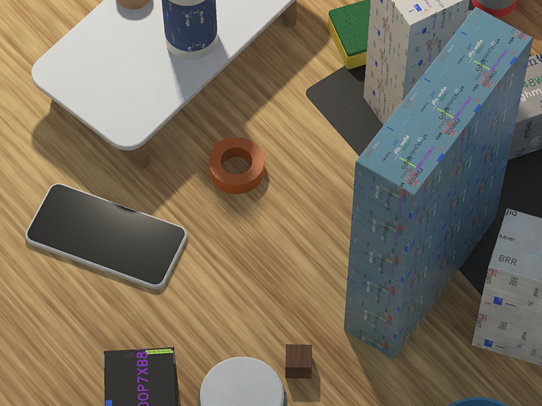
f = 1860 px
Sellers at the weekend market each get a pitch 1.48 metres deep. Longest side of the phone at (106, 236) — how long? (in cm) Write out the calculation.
Depth ~ 184.4 cm
Endpoints: (37, 210), (176, 261)
Apparent size = sqrt((176 - 37)**2 + (261 - 210)**2) = 148 px
Physical size = depth * apparent size / focal length = 184.4 * 148 / 1860 = 14.7 cm
